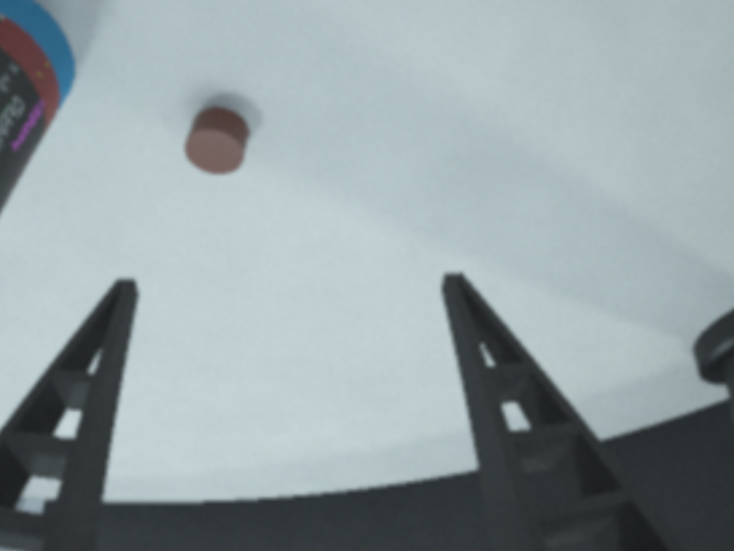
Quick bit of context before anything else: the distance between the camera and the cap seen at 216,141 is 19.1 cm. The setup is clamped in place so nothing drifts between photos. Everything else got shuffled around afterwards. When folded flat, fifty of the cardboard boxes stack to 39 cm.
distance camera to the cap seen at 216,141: 19.1 cm
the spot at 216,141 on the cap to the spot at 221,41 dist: 3.6 cm
